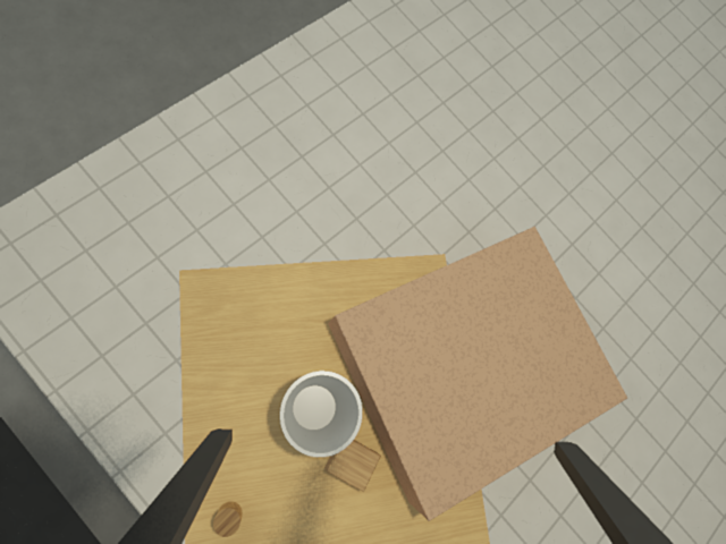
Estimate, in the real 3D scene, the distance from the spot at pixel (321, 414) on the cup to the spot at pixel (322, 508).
9.3 cm.

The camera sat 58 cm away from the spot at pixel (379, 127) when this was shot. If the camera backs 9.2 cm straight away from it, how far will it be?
67.2 cm.

